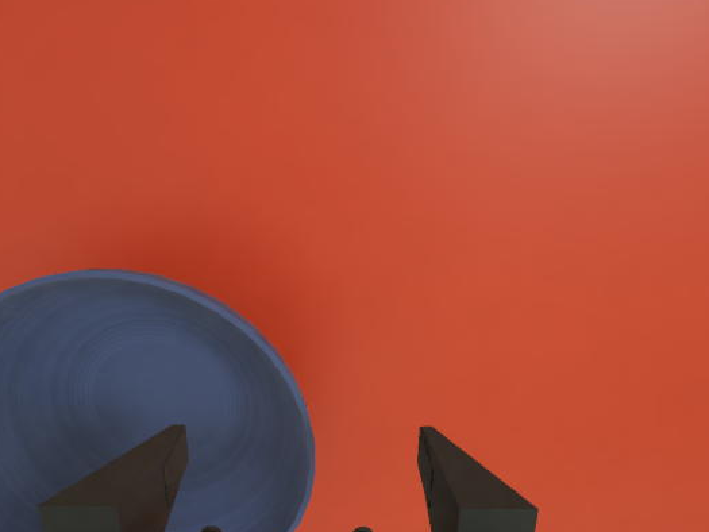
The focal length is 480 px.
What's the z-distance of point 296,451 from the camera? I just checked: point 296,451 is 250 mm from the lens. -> 250 mm
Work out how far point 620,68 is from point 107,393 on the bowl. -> 313 mm
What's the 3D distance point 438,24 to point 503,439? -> 226 mm
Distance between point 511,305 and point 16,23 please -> 278 mm
